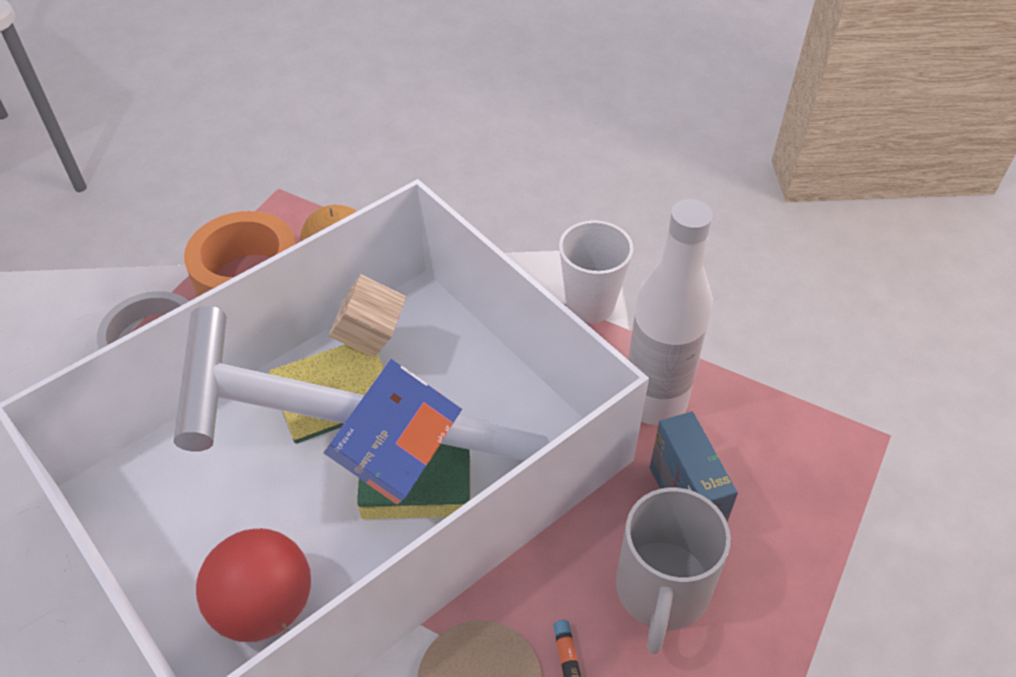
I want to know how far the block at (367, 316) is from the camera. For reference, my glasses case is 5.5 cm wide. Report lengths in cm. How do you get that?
Real size ≈ 4.9 cm
Edges: (342, 304), (394, 328)
Apparent size = √((394 − 342)² + (328 − 304)²) = 57 px
Focal length ≈ 960 px
Distance = focal length × real size / apparent size = 960 × 4.9 / 57 = 82.5 cm
